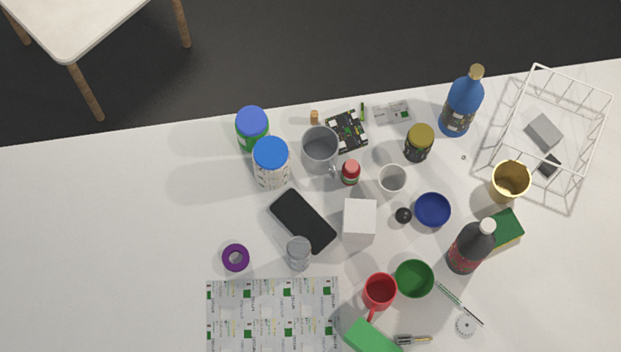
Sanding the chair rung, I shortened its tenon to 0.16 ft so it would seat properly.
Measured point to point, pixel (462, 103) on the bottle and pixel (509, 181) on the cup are 0.8 ft apart.
